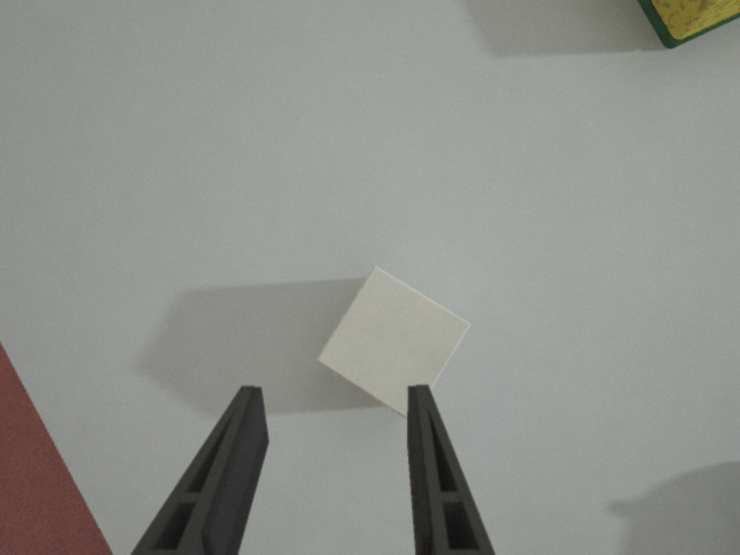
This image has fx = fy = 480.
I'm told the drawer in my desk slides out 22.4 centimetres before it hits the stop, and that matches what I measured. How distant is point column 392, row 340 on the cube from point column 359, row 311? 1.6 centimetres
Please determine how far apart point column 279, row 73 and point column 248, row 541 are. 20.9 centimetres
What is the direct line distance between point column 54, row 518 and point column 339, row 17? 70.4 centimetres
